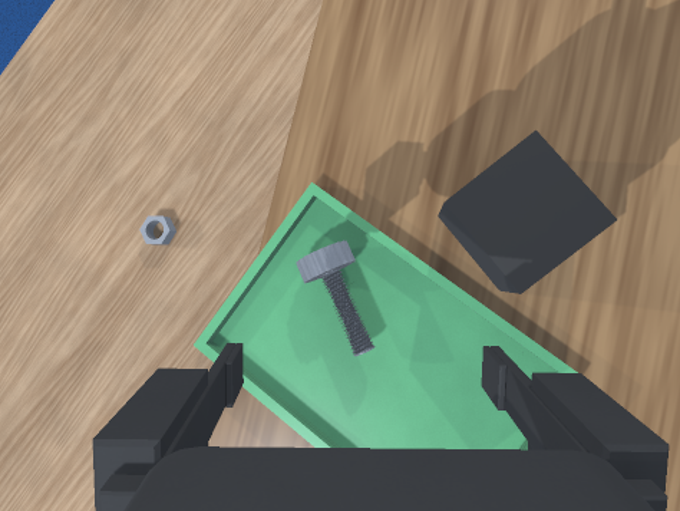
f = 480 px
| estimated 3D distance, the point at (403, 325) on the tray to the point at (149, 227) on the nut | 6.1 in |
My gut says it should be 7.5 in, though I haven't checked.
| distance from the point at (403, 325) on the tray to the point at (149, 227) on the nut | 6.1 in |
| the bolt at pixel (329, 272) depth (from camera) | 9.6 in |
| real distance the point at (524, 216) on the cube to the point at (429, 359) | 3.6 in |
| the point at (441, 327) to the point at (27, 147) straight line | 10.8 in |
